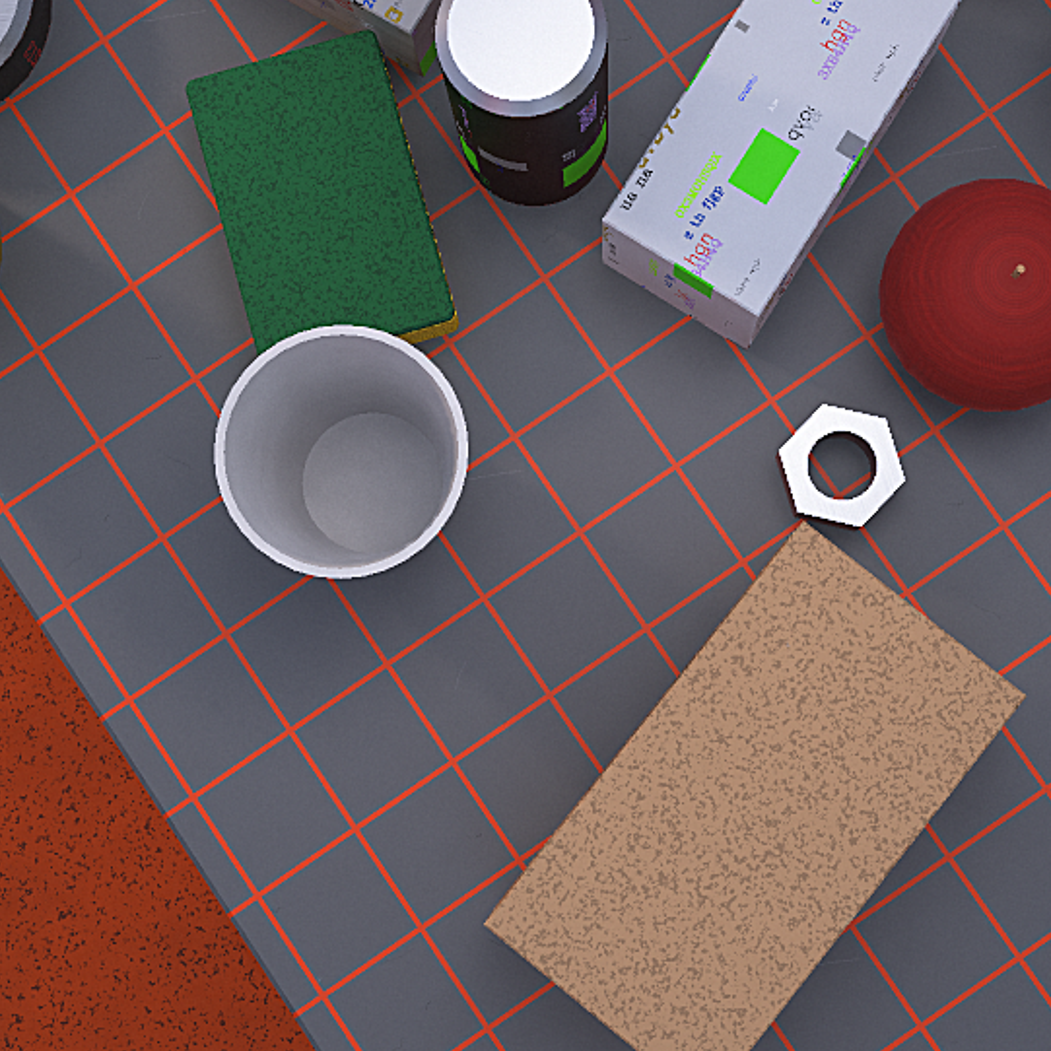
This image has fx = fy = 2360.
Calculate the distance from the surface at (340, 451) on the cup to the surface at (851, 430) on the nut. Around 180mm.
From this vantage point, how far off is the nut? I'd estimate 815mm.
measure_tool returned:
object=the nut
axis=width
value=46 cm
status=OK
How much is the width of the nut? That 46 cm doesn't fit this picture. I'd estimate 46mm.
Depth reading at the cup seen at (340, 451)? 838mm.
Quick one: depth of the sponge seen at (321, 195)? 822mm or so.
